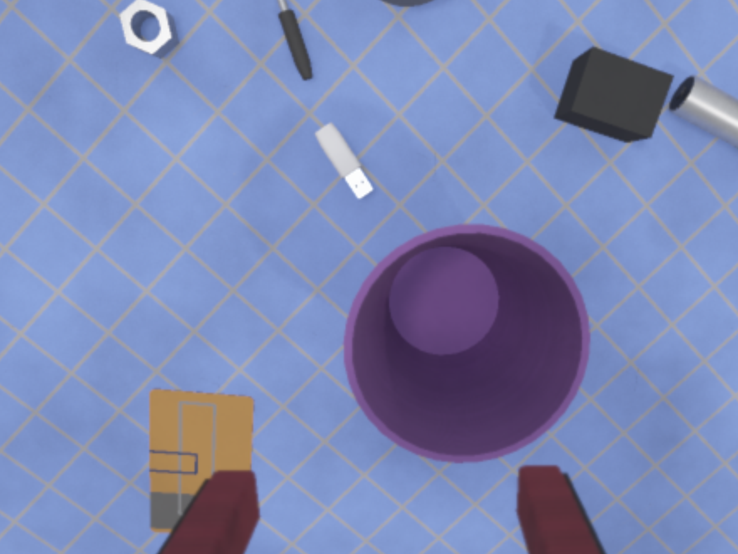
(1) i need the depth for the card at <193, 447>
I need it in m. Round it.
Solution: 0.3 meters.
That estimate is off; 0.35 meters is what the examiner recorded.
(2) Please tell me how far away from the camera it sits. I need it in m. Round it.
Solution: 0.35 meters.
